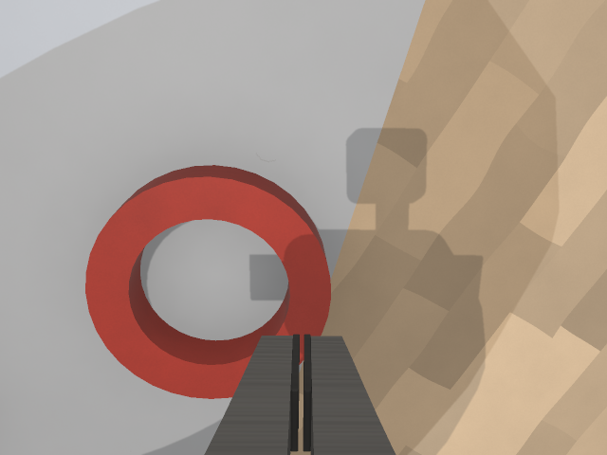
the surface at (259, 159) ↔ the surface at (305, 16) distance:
6.9 cm.
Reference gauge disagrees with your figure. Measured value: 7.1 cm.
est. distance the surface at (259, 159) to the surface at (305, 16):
7.1 cm.
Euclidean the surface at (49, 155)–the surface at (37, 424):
15.7 cm.
